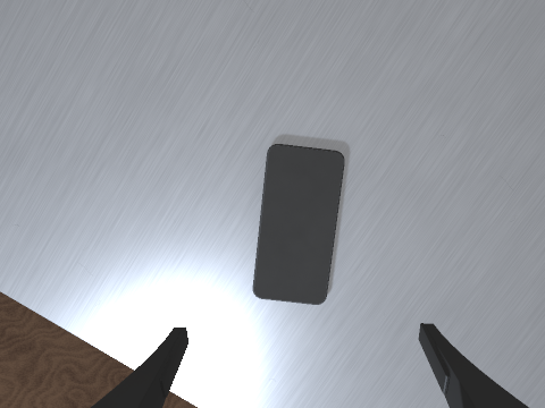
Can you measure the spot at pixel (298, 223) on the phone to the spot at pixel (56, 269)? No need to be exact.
Looks like 25 cm.

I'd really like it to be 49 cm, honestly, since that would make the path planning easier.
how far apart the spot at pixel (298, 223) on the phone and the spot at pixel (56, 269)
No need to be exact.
Approximately 25 cm.

